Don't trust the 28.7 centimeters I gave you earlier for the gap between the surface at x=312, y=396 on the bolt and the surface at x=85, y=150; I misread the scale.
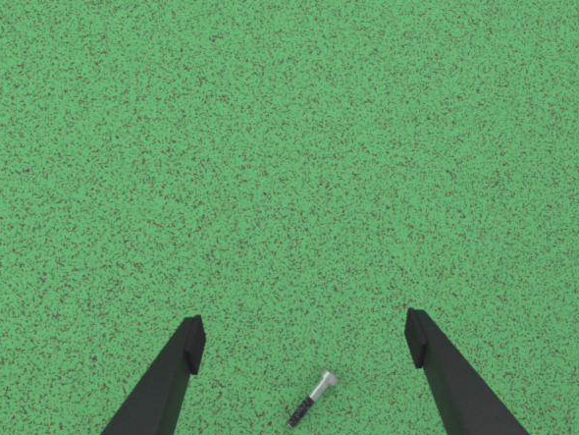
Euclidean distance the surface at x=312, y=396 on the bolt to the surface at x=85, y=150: 25.2 centimeters
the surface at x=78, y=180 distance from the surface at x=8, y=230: 6.1 centimeters
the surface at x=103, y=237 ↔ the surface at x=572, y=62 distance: 43 centimeters
